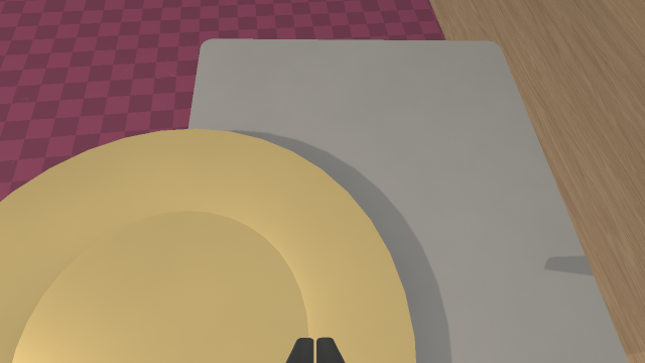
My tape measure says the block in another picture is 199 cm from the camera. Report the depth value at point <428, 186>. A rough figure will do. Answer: That's 23 cm.
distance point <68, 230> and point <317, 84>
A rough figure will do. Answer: Roughly 20 cm in a straight line.
